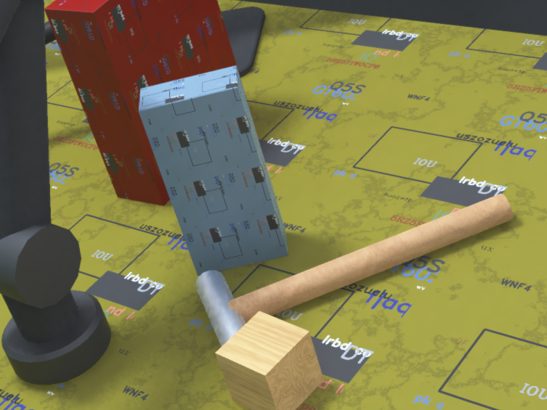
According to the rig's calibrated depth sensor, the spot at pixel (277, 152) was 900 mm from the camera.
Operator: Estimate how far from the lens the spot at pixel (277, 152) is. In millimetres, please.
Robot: 900 mm
